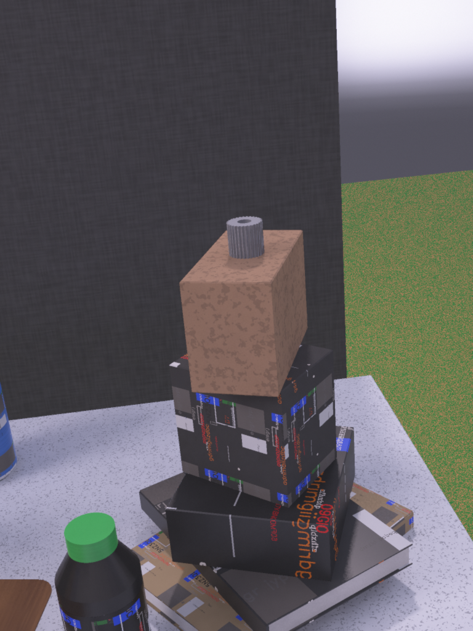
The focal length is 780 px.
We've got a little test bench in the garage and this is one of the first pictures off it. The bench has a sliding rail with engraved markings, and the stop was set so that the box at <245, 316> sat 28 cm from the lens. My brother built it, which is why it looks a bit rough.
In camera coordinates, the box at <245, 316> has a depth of 28 cm.
